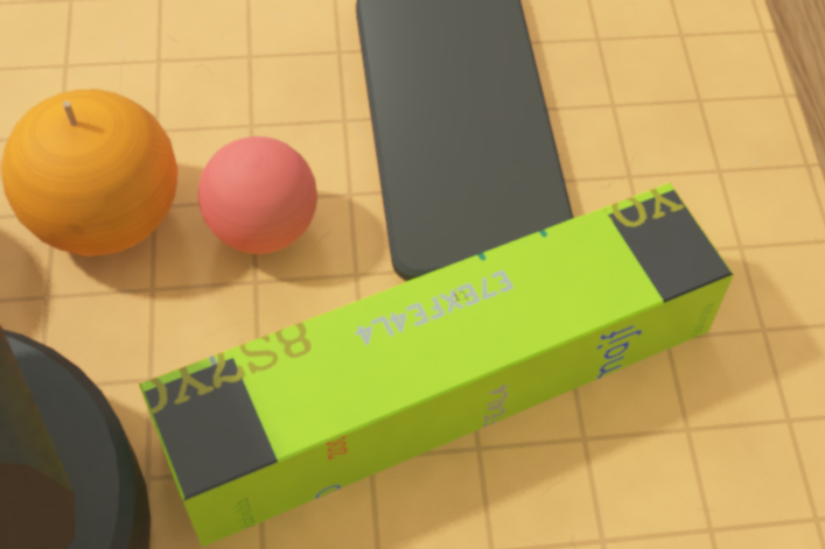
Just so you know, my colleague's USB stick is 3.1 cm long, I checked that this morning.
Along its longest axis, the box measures 19.3 cm.
